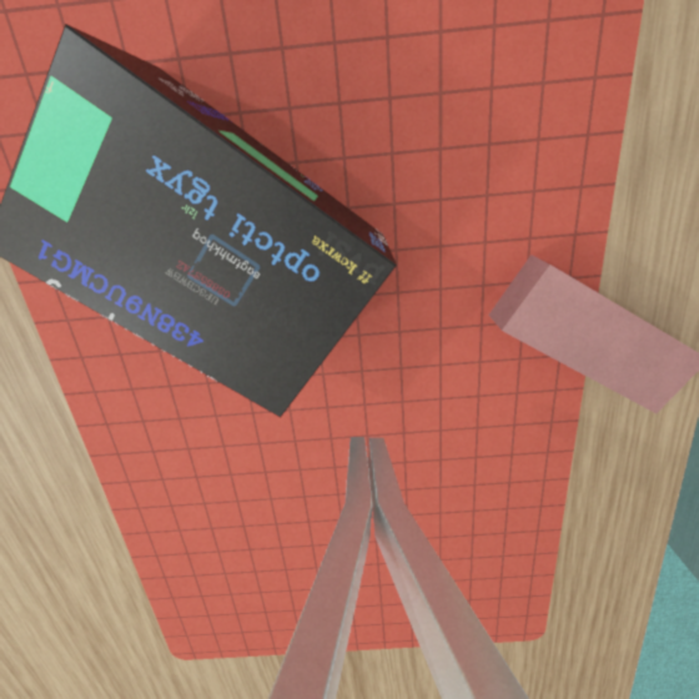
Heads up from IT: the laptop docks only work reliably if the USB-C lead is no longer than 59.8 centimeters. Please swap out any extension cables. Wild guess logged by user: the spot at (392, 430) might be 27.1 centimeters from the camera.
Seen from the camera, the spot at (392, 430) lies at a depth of 25.3 centimeters.
